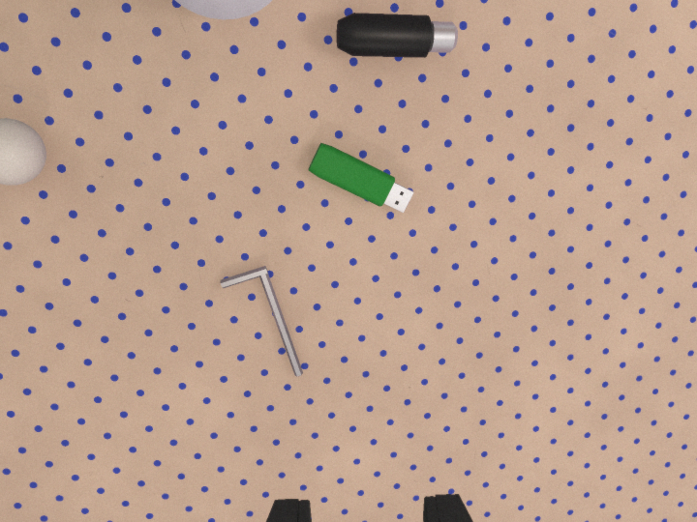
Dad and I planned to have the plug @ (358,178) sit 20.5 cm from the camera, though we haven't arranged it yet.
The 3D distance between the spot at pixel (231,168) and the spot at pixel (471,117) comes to 12.4 cm.
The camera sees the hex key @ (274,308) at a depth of 30 cm.
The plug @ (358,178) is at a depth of 28.4 cm.
